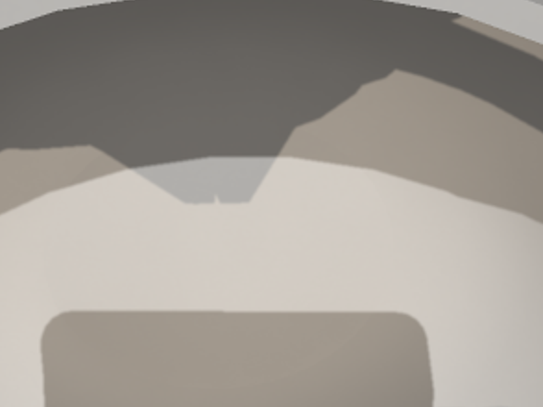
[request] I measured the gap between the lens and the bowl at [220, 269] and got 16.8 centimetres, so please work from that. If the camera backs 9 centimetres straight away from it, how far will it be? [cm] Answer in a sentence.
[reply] Going by the figure you gave, it's 25.8 centimetres.
